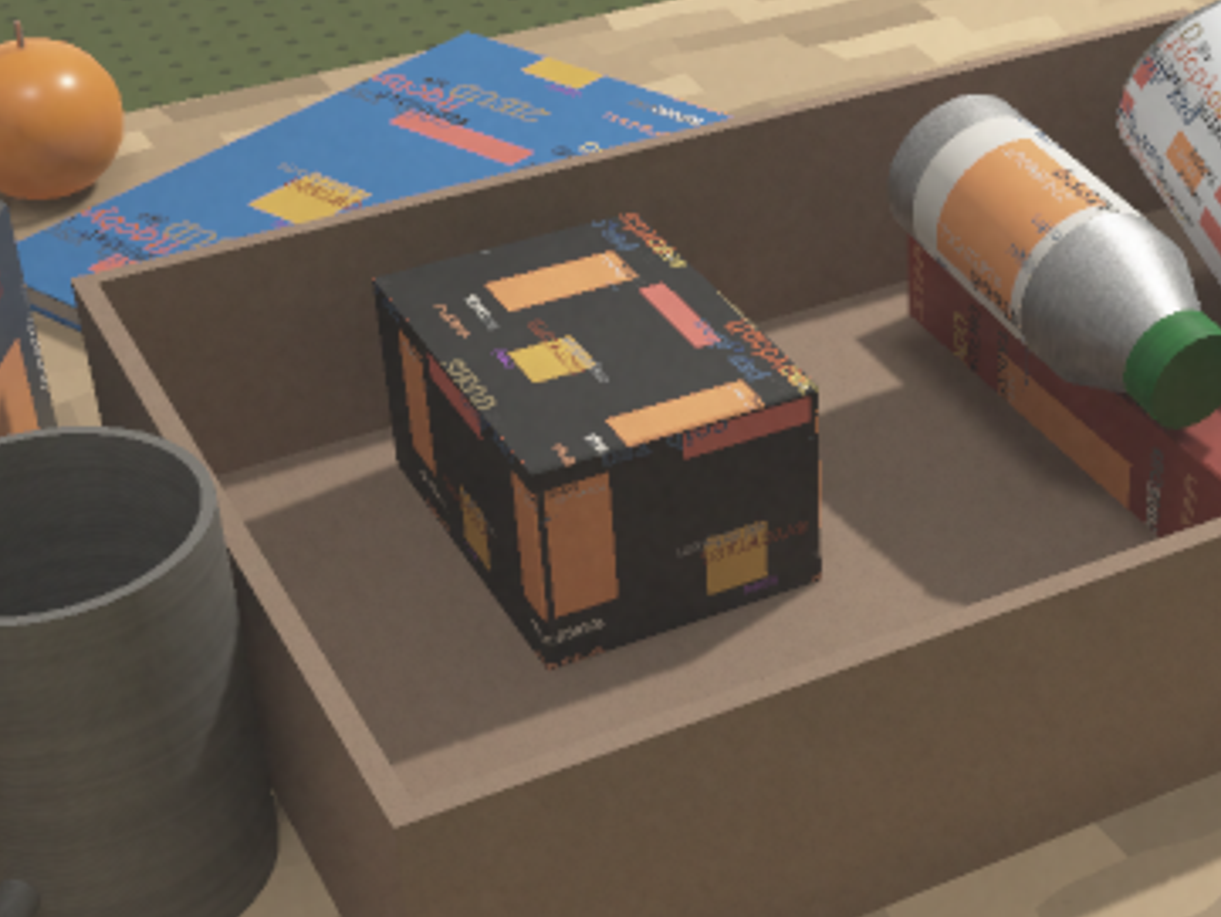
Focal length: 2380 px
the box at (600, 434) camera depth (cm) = 61
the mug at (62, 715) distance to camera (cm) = 50.4
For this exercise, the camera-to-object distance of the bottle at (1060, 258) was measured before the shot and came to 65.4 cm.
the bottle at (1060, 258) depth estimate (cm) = 65.4
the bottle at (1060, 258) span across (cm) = 4.8
